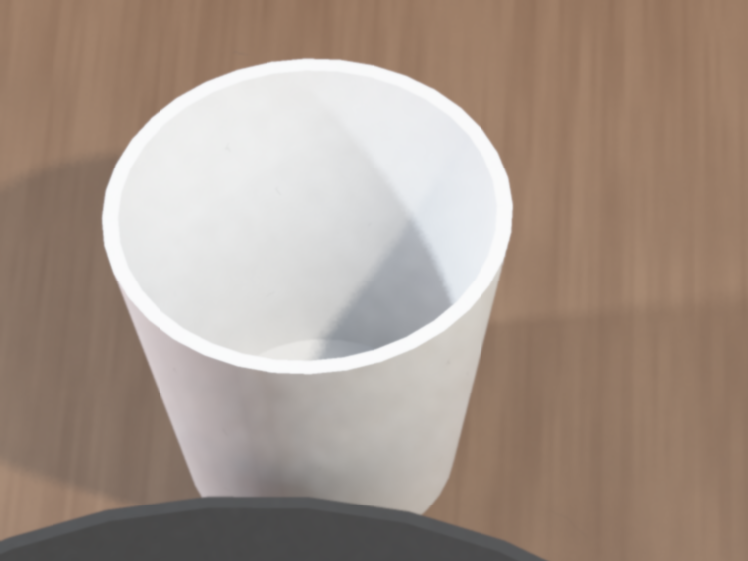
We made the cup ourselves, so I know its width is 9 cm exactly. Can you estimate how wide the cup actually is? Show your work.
Actual span ≈ 9.0 cm (given)
No estimate is needed, so the answer is 9.0 cm.
